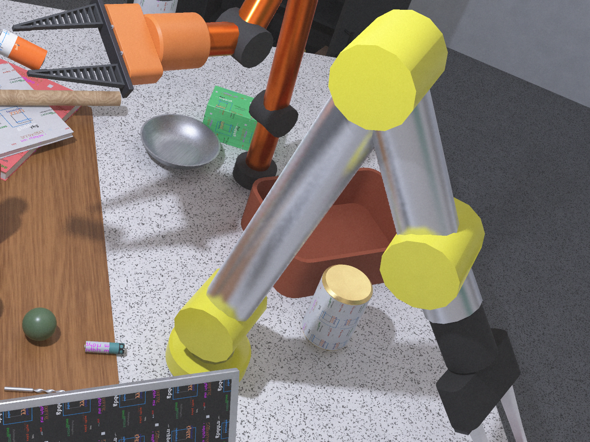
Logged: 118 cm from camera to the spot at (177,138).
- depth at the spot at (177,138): 118 cm
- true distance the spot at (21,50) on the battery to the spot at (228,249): 40 cm
